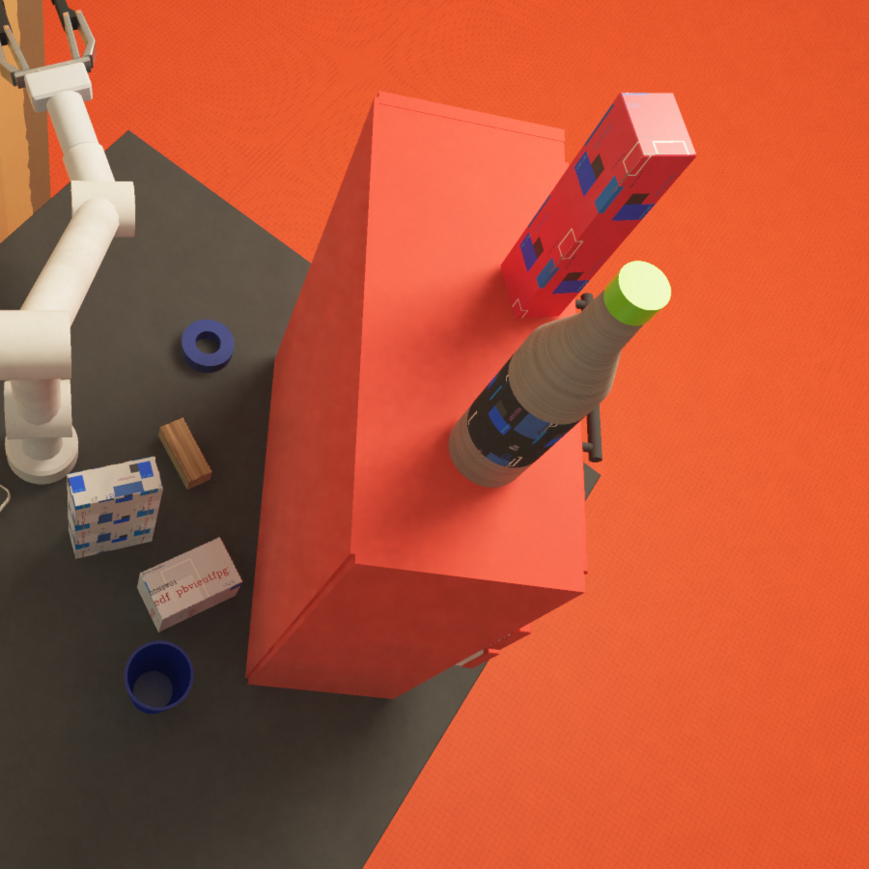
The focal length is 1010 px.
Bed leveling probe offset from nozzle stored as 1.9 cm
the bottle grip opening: 5.8 cm
